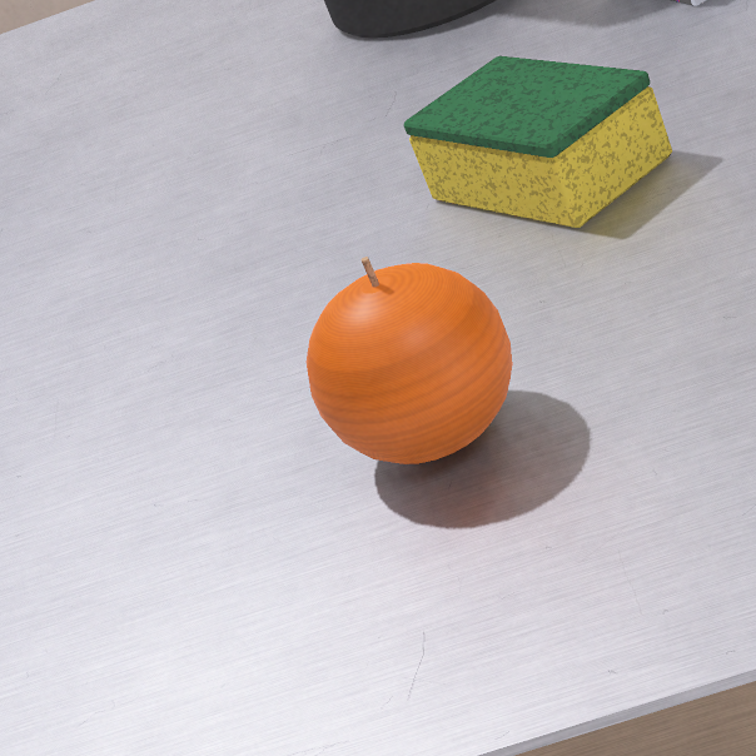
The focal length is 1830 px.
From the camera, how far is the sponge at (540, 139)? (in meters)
The sponge at (540, 139) sits about 0.701 m away.
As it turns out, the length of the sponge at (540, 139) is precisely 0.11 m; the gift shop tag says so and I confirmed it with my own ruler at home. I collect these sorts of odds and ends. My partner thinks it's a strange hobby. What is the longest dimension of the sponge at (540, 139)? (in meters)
0.11 m end to end.
